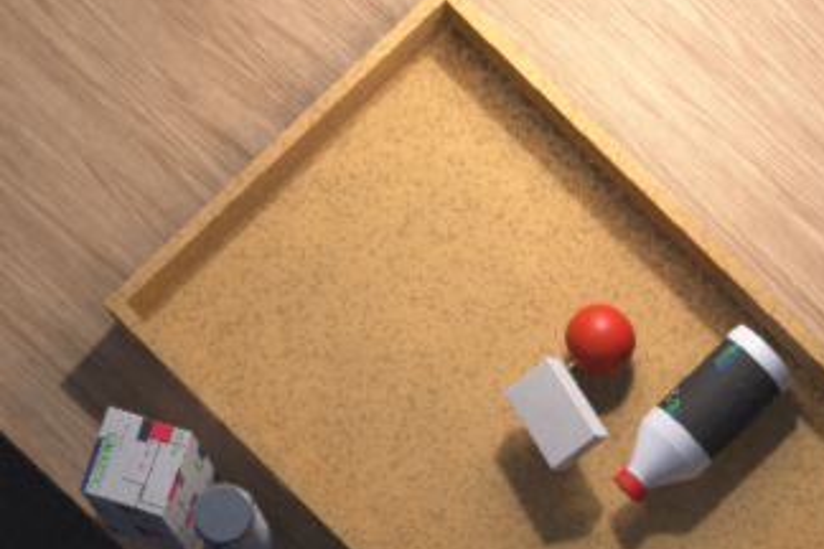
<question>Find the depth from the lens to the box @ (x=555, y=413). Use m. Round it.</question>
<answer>Close to 3.8 meters.</answer>
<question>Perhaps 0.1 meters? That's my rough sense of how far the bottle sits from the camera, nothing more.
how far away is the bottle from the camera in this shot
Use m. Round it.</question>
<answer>I'd say 3.8 meters.</answer>
